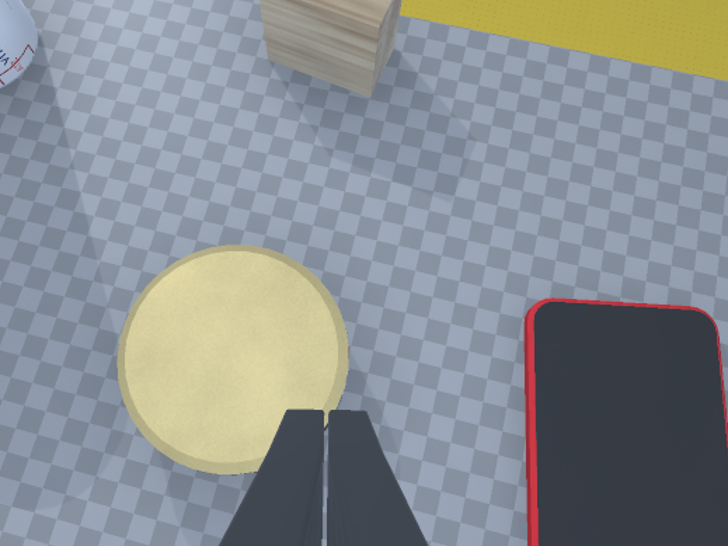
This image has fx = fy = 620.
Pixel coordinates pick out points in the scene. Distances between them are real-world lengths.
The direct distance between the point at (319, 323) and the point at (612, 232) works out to 14 centimetres.
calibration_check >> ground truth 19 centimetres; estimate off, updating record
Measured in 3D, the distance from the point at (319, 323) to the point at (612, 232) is 19 centimetres.
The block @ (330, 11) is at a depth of 33.7 centimetres.
